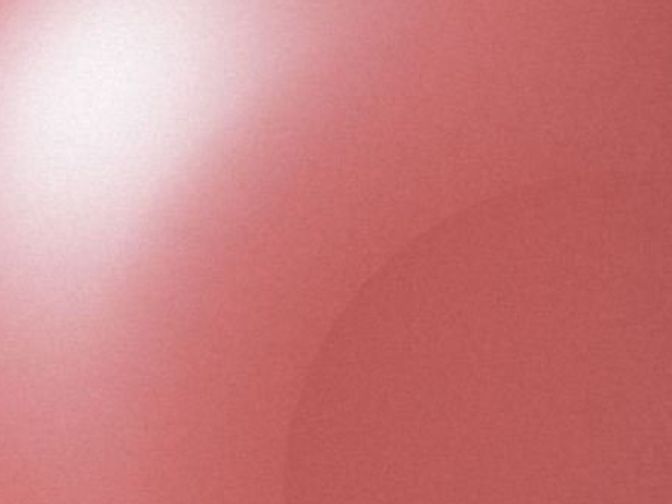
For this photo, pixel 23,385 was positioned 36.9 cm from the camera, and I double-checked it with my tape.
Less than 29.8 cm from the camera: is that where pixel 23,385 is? no
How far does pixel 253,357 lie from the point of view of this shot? 38.3 cm
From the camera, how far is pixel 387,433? 37.6 cm
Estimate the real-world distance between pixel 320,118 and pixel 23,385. 7 cm
